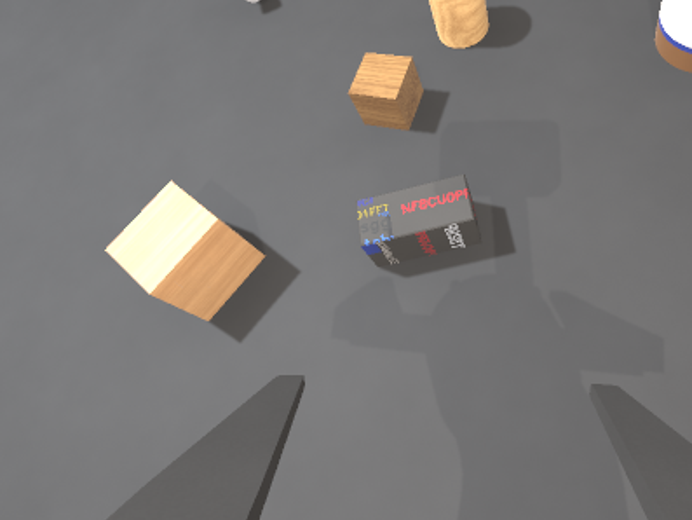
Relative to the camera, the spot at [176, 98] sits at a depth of 0.433 m.
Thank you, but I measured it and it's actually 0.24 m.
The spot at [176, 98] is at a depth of 0.24 m.
